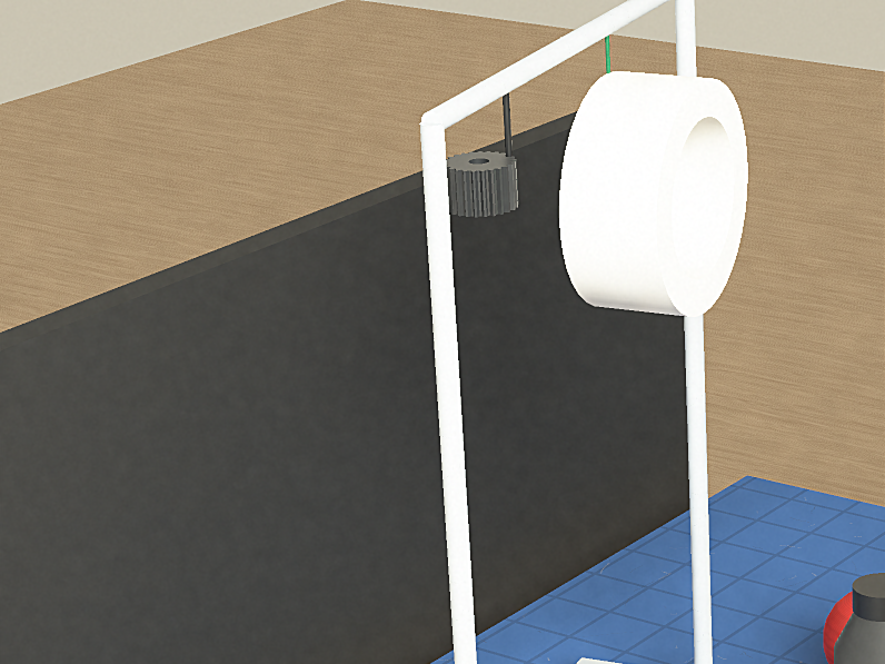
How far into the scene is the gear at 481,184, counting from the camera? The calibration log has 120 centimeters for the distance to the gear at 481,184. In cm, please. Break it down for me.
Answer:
Distance ~ 120.0 cm (from the question)
No estimate is needed, so the answer is 120.0 cm.
